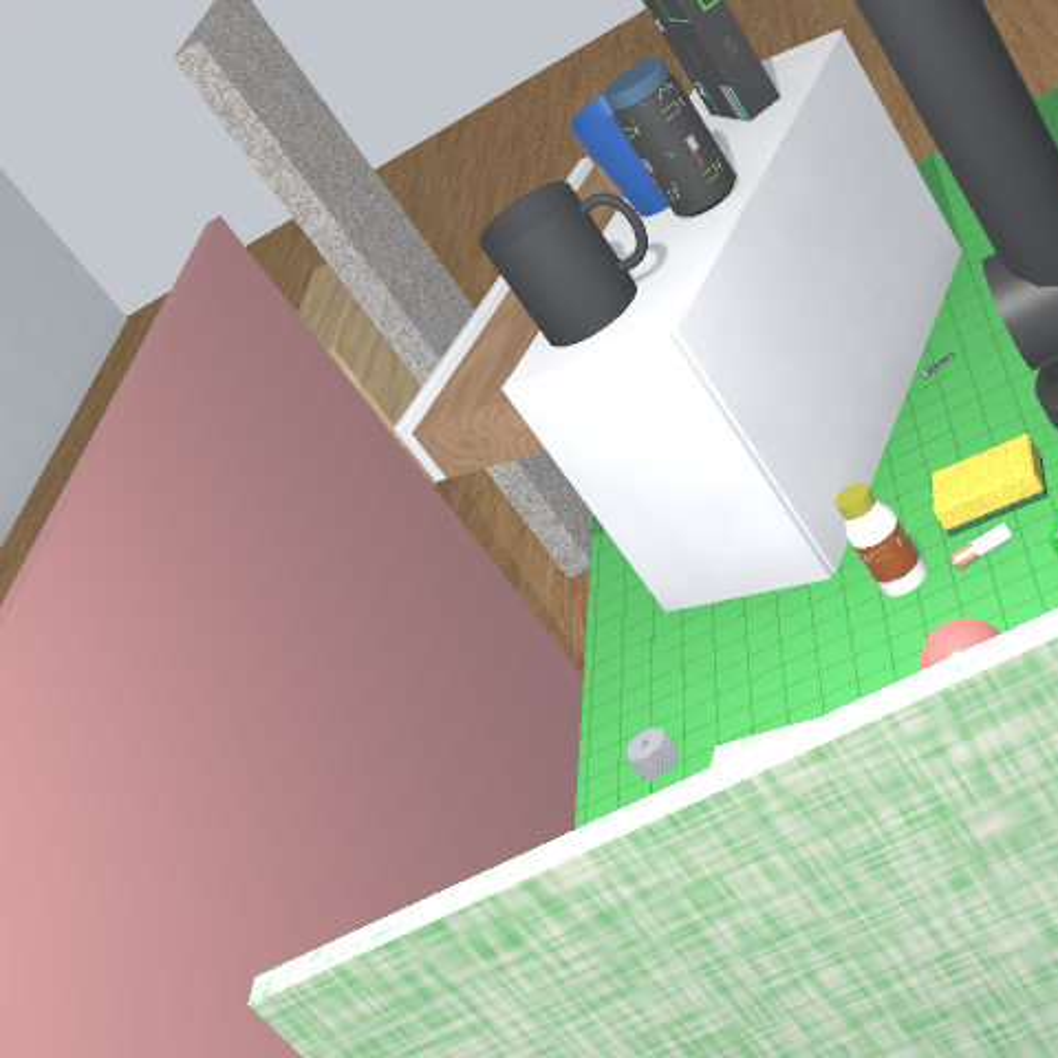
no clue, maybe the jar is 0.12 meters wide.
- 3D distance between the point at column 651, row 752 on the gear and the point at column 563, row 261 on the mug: 0.4 meters
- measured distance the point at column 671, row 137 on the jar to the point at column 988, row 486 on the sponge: 0.4 meters
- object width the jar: 0.06 meters
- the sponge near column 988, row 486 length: 0.09 meters
